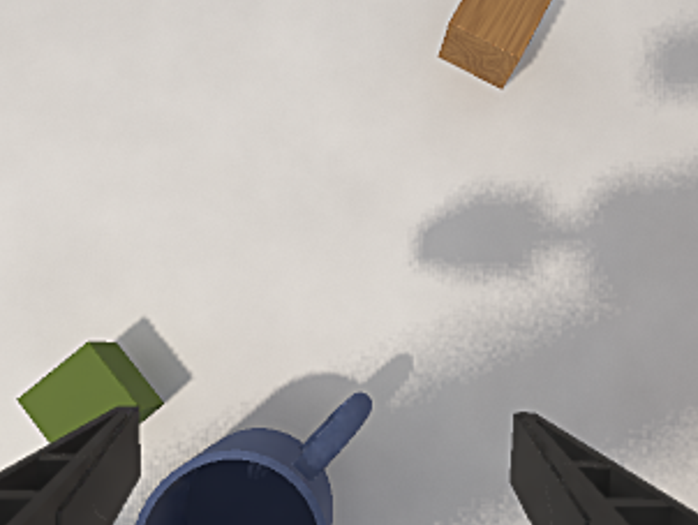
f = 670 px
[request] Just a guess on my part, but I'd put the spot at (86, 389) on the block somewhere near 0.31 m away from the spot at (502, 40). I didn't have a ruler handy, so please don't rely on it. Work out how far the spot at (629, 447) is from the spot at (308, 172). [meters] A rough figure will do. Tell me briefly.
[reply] approx 0.2 m
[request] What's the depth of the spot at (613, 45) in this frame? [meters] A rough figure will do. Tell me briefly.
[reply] 0.34 m, roughly.
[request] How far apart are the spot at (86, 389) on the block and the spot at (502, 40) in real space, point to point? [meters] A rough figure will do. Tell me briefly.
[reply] I'd say 0.24 m.
